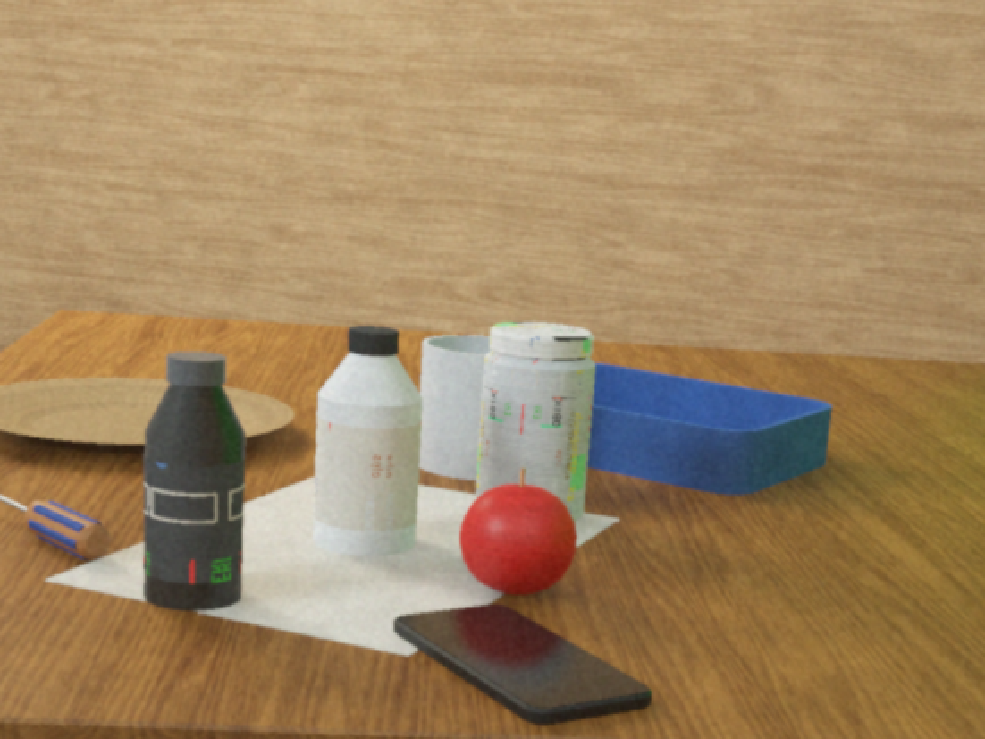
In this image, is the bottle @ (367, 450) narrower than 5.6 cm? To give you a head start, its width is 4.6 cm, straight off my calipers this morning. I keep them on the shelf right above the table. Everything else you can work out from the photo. Yes
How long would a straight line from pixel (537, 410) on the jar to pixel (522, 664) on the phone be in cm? The straight-line distance between pixel (537, 410) on the jar and pixel (522, 664) on the phone is 21.8 cm.
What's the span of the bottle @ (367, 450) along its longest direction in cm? The true length of the bottle @ (367, 450), not its pixel size, is 10.4 cm.
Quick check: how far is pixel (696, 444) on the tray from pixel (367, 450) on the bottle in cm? A string stretched from pixel (696, 444) on the tray to pixel (367, 450) on the bottle would measure 24.7 cm.
